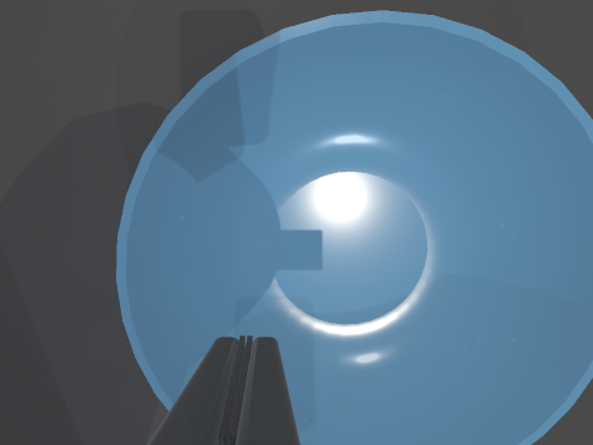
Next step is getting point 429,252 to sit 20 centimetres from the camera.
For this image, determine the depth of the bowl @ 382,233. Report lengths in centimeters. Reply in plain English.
Maybe 16.2 centimetres.
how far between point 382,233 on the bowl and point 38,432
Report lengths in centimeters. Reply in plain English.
approx 18.3 centimetres
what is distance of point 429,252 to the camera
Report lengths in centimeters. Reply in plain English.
Roughly 16.4 centimetres.
